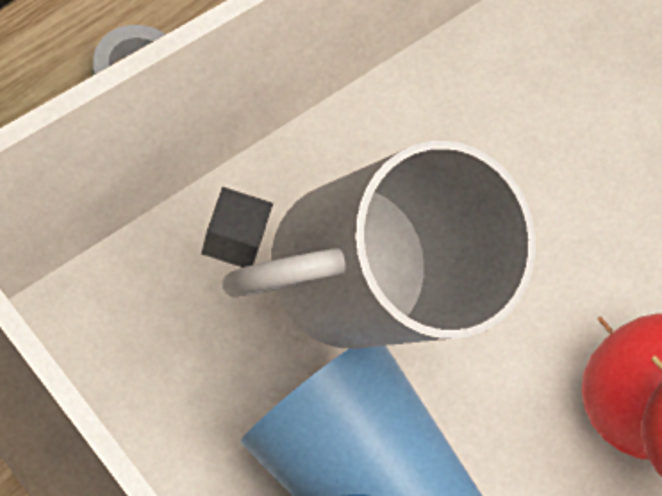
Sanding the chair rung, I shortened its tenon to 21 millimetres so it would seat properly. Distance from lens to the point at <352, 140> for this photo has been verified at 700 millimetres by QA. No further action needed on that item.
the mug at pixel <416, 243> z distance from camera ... 580 millimetres.
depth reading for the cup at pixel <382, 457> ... 556 millimetres.
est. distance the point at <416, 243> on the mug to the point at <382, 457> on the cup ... 96 millimetres.
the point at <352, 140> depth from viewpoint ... 700 millimetres.
